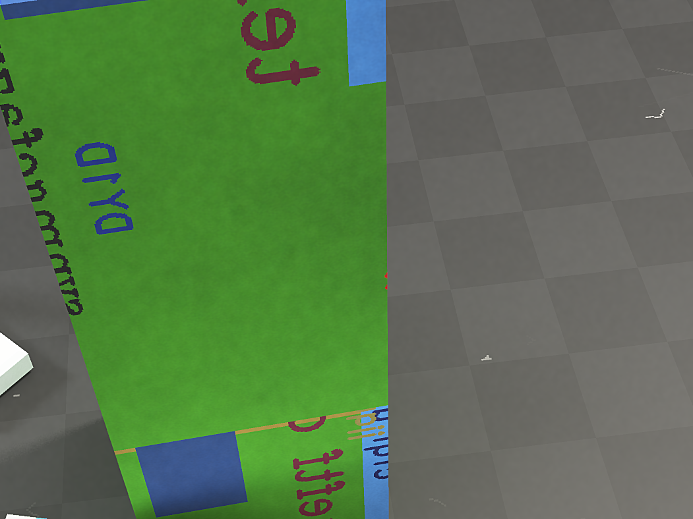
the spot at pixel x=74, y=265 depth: 242 millimeters
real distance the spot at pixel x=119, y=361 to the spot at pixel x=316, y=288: 50 millimeters
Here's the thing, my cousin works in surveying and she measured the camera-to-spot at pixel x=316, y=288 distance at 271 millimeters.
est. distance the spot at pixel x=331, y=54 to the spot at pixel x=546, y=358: 215 millimeters
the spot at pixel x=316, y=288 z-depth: 271 millimeters
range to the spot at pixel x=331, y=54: 221 millimeters
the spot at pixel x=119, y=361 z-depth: 278 millimeters
